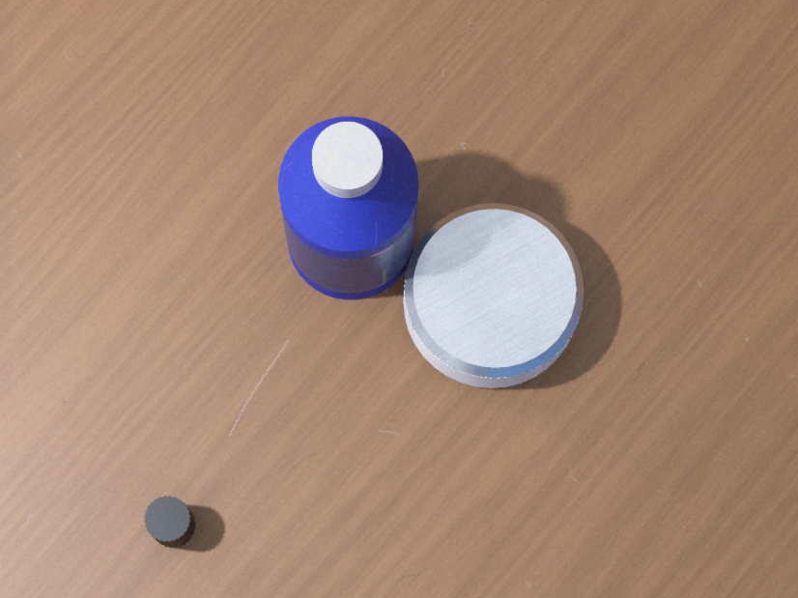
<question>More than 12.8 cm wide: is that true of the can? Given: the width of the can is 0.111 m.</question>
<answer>No</answer>
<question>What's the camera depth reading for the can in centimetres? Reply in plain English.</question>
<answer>It's 120.1 cm away.</answer>
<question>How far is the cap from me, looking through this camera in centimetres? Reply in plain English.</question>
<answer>The camera is 118.1 cm from the cap.</answer>
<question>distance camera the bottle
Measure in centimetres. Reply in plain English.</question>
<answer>That's 110.2 cm.</answer>
